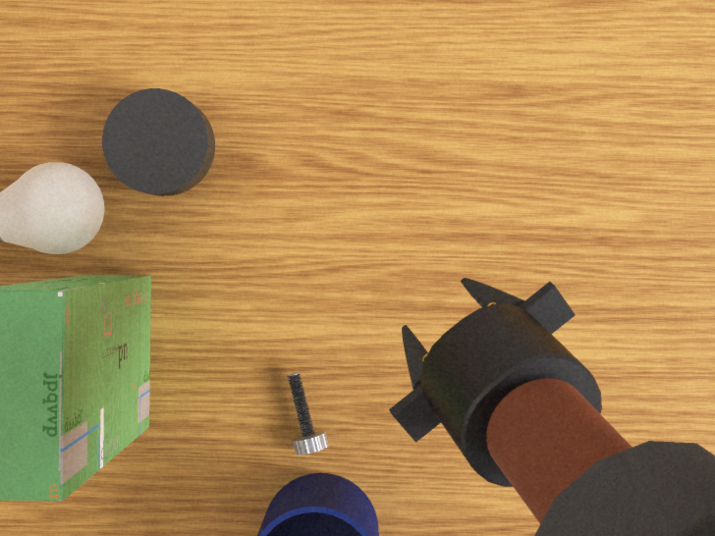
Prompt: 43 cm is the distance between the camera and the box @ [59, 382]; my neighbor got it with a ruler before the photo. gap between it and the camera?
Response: 43 cm

